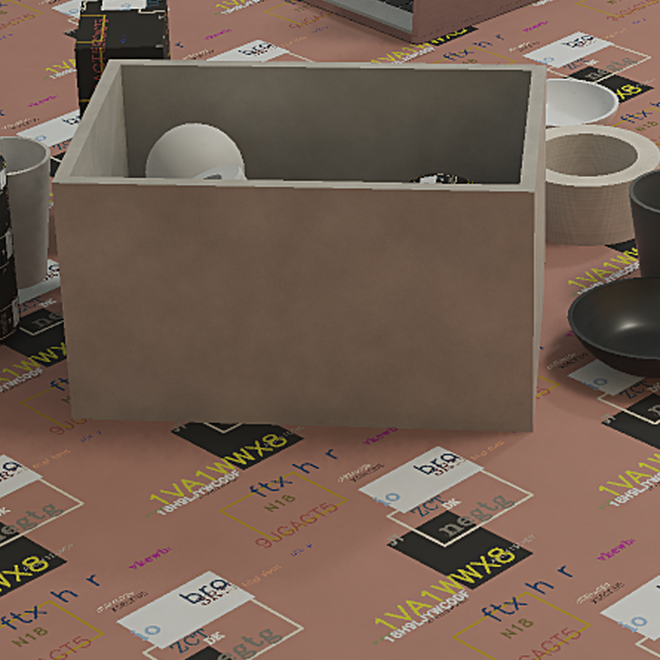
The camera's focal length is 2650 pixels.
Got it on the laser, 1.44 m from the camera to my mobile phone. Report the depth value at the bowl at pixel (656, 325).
Depth: 1.8 m.

